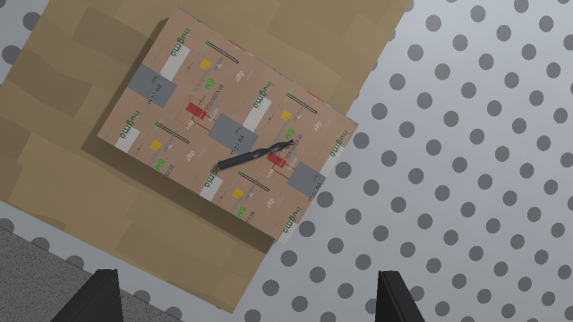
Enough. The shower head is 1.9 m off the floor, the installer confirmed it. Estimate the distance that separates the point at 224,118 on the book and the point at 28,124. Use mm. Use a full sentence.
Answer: Between the point at 224,118 on the book and the point at 28,124, the distance is 190 mm.
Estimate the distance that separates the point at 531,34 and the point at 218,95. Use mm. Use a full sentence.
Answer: The distance from the point at 531,34 to the point at 218,95 is 356 mm.
